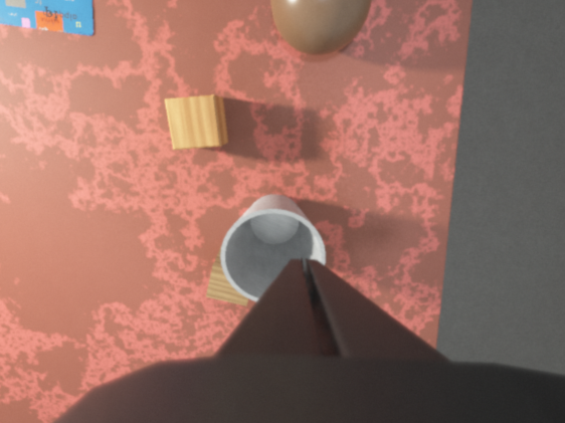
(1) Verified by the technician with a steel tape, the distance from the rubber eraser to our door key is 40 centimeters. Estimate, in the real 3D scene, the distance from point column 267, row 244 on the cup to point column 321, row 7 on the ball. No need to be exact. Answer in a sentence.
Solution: I'd say 19 centimeters.
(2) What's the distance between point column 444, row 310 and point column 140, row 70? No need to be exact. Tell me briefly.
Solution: Somewhere around 138 centimeters.
